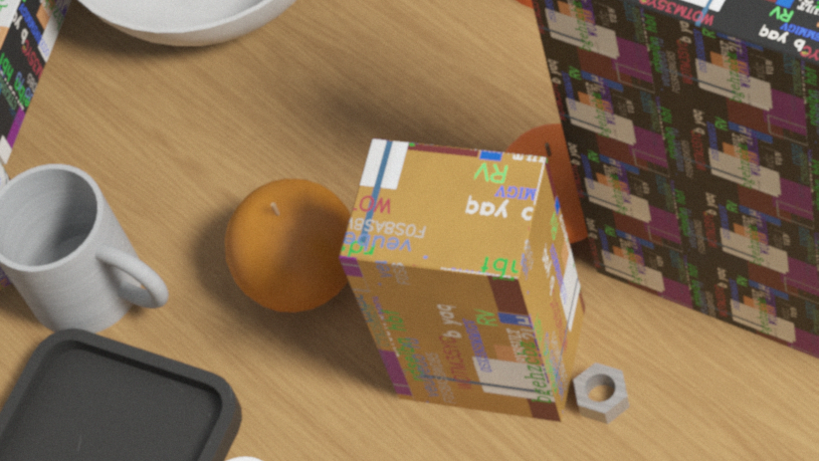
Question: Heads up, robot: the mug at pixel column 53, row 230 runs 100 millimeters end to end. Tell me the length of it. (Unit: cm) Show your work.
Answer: Physical size = 10.0 cm, as given
So the length is 10.0 cm.
